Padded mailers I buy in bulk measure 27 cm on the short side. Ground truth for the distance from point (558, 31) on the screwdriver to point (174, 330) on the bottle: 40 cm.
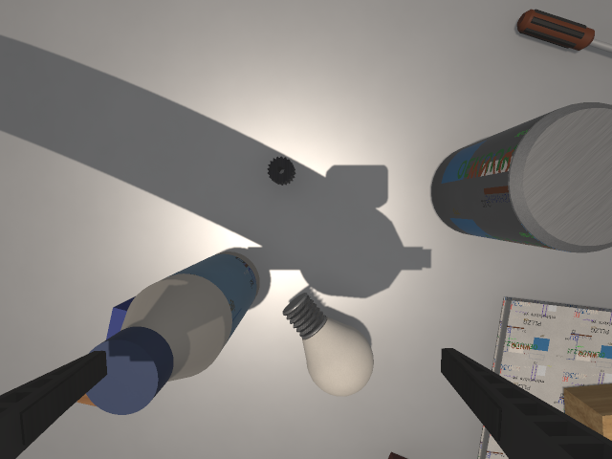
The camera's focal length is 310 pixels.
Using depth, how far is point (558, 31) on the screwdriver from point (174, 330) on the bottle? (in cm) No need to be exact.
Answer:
40 cm, as you mentioned.
